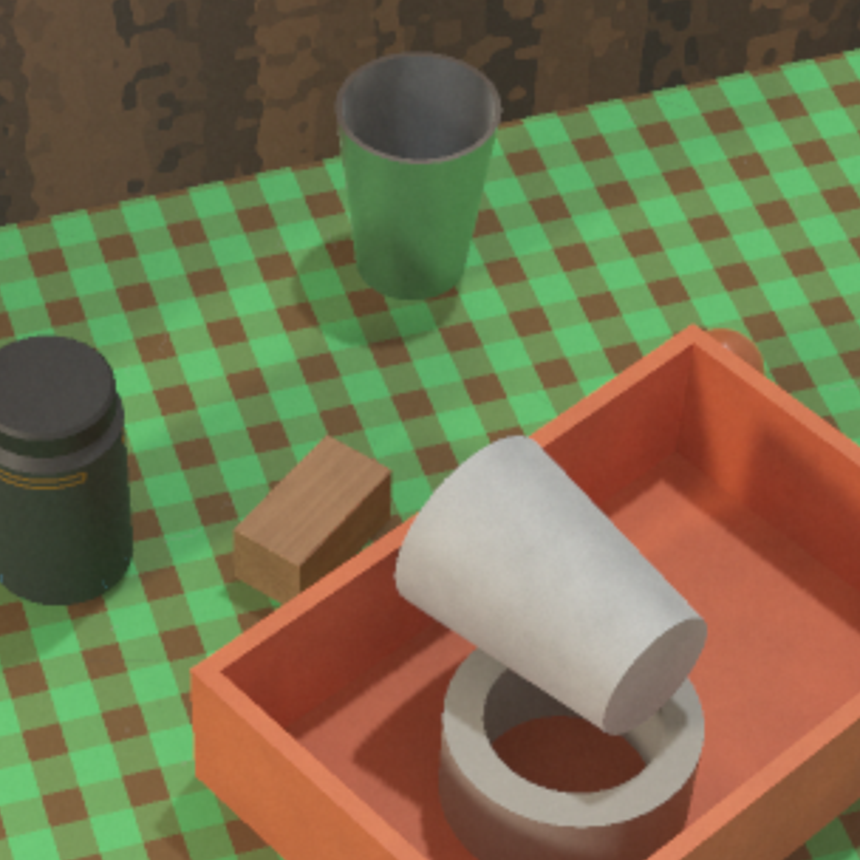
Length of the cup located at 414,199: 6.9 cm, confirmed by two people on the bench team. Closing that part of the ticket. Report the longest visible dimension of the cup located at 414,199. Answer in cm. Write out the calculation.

Actual size = 6.9 cm (given)
No estimate is needed, so the answer is 6.9 cm.
